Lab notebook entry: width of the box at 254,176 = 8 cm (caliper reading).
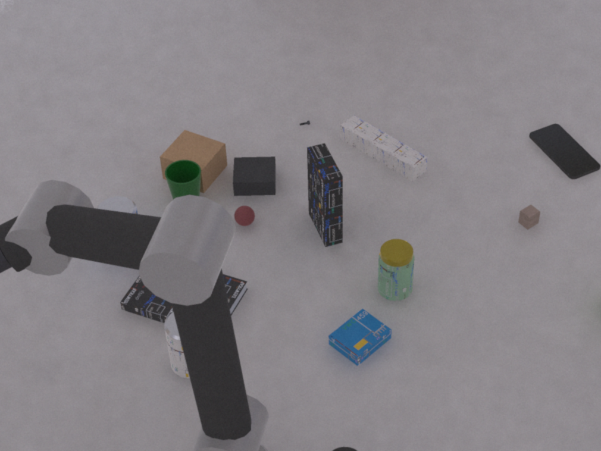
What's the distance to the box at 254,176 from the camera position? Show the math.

True span = 8.0 cm (as stated)
Edge pixels: (233, 176), (275, 176)
Apparent span = 275 - 233 = 42 px
Focal length ~ 1140 px
Depth = focal length * true span / apparent span = 1140 * 8.0 / 42 = 217.1 cm
